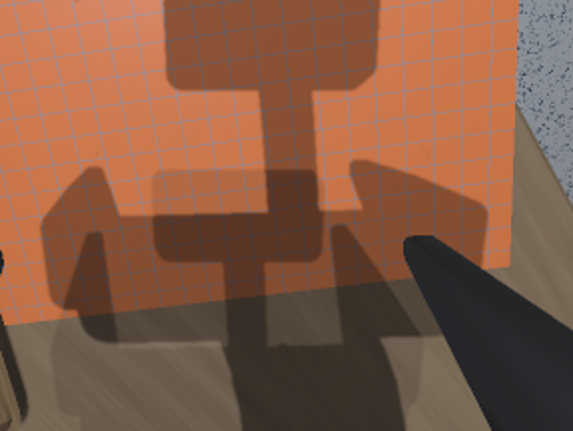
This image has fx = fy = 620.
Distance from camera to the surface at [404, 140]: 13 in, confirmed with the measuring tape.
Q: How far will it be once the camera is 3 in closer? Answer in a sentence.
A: Going by the figure you gave, it's 10 in.
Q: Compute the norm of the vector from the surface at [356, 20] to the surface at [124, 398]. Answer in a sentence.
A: The distance from the surface at [356, 20] to the surface at [124, 398] is 10.4 in.
